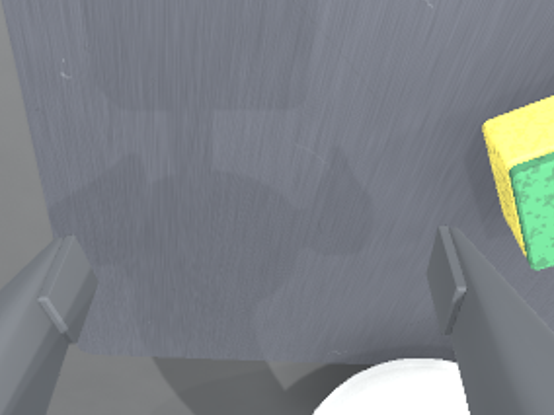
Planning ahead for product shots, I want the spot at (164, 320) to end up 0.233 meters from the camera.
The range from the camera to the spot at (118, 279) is 0.255 meters.
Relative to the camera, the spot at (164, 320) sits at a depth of 0.282 meters.
